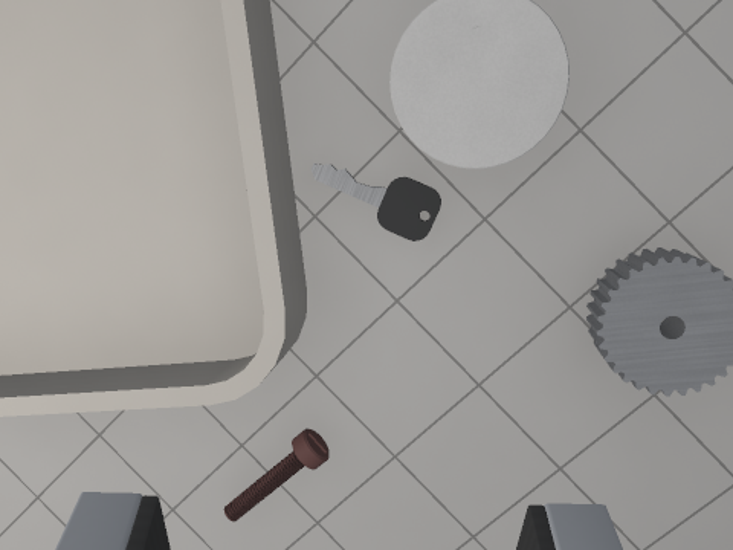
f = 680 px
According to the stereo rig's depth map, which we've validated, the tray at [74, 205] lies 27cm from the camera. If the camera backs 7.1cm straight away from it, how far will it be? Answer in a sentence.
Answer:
Going by the figure you gave, it's 34.1cm.
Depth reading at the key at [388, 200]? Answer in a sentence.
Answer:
That's 25.1cm.
